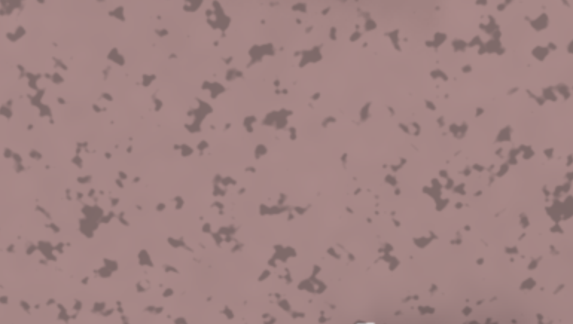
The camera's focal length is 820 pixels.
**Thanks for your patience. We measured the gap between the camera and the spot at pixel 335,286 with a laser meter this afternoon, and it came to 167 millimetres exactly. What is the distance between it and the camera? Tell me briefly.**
The stated value is 167 millimetres.

